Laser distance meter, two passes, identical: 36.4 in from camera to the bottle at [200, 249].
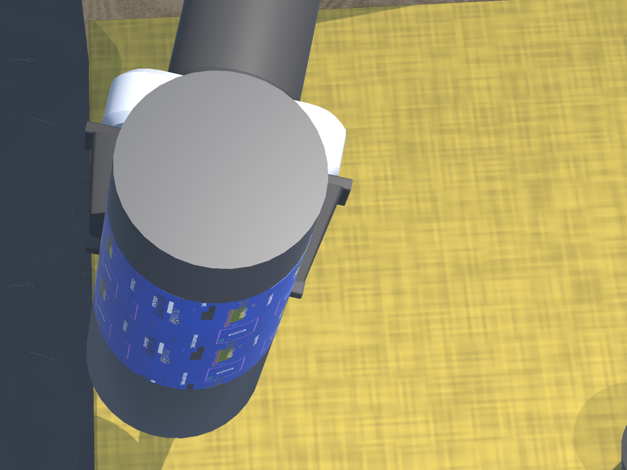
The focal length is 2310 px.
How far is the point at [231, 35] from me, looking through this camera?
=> 43.3 in.
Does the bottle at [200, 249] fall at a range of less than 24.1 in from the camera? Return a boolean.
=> False
